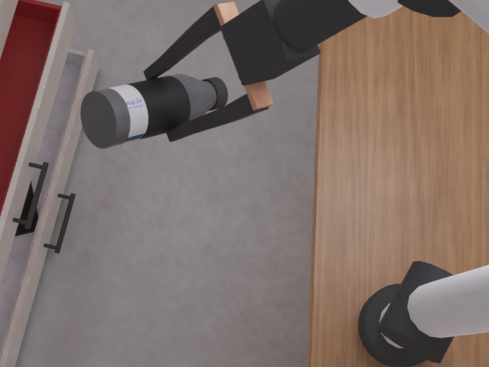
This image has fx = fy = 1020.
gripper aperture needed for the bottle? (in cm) 4.8
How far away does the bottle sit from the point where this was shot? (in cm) 87.2
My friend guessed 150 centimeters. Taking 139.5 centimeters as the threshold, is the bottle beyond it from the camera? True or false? false
